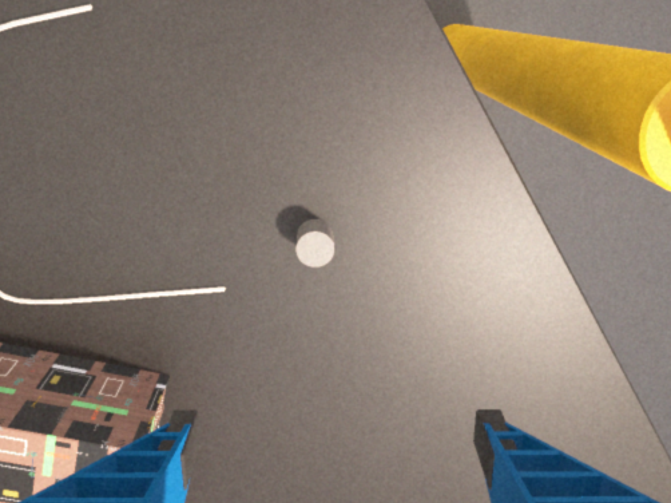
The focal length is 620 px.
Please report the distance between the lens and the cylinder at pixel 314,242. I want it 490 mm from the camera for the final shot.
~422 mm

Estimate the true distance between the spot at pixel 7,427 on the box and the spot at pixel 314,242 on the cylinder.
~228 mm

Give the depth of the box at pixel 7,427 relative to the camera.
~395 mm

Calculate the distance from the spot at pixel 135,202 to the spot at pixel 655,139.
~358 mm

